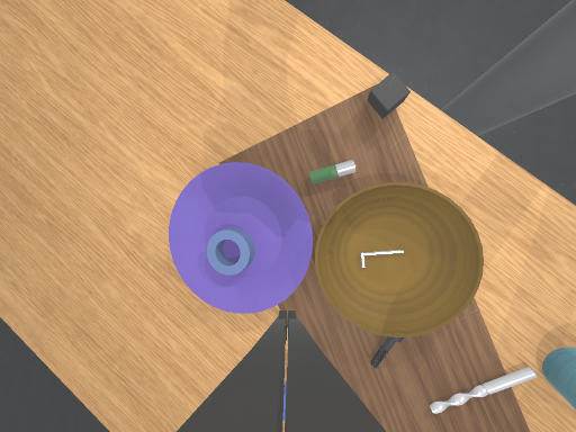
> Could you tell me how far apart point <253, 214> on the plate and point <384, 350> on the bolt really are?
about 216 mm
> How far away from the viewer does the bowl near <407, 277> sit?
about 268 mm
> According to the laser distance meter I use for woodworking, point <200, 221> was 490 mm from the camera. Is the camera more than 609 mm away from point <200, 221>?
no
